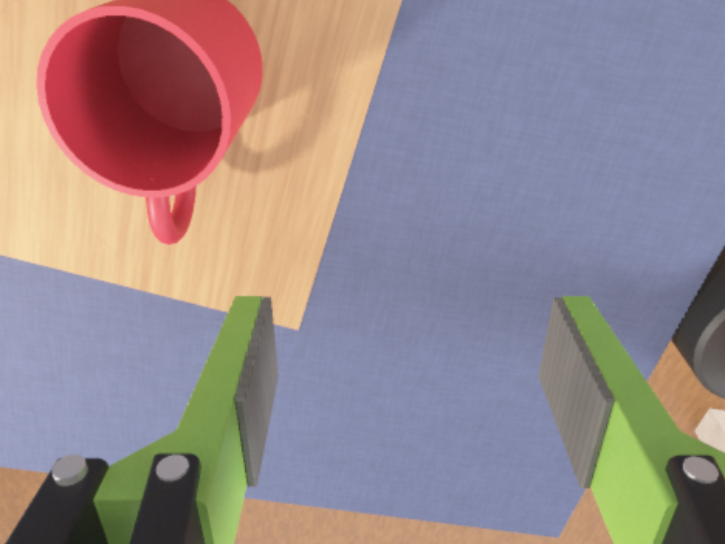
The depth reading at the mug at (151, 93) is 297mm.
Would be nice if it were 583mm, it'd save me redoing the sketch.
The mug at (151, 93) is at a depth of 297mm.
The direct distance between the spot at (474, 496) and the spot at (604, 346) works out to 374mm.
